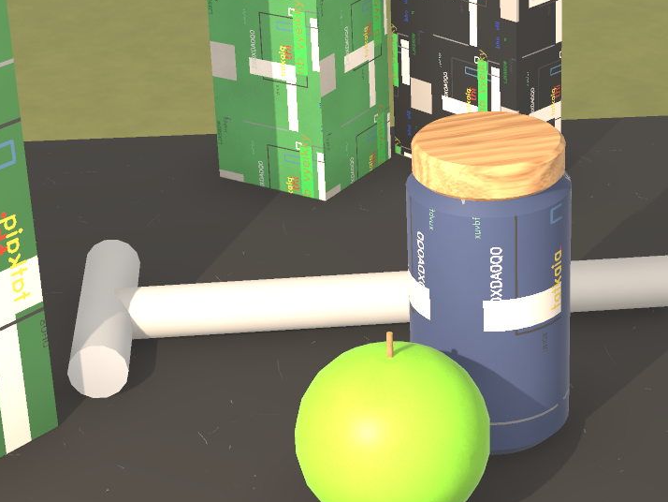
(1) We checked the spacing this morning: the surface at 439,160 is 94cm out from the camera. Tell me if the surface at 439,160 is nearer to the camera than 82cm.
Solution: no
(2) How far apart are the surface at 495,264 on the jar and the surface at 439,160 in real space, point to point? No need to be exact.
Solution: approximately 6cm
